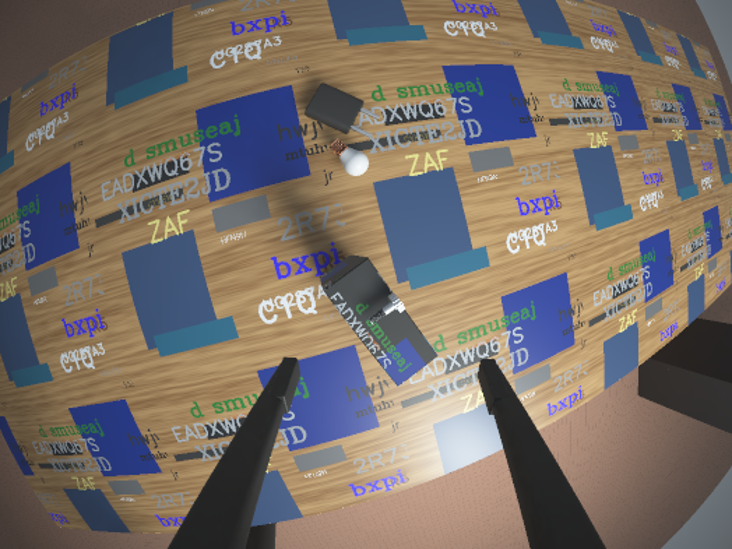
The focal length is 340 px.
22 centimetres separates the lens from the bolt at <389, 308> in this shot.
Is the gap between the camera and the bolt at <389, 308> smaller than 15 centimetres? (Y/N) N
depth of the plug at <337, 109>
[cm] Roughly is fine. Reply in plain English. The camera is 30 centimetres from the plug at <337, 109>.
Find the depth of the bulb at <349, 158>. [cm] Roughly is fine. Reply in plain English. 30 centimetres.
